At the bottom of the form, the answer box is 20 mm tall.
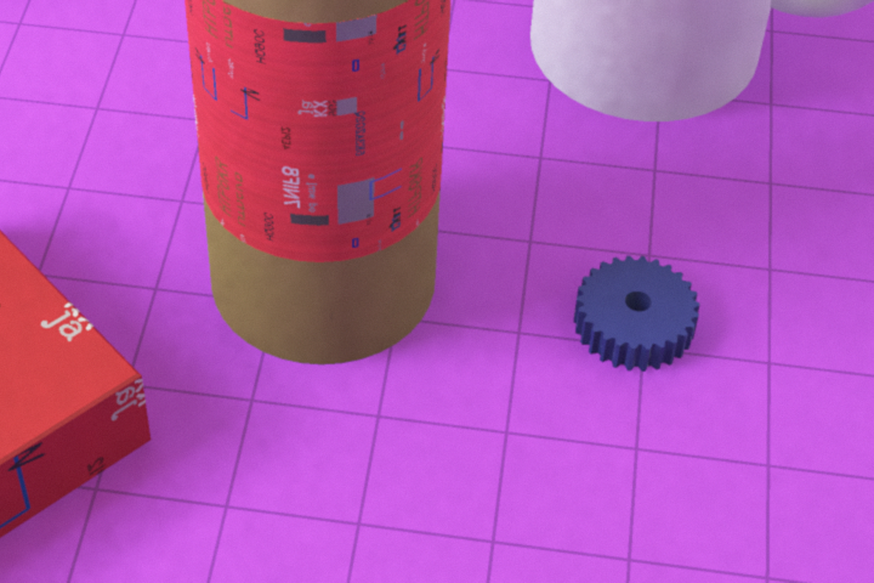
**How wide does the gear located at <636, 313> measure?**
Maybe 31 mm.

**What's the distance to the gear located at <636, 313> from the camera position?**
Looks like 459 mm.

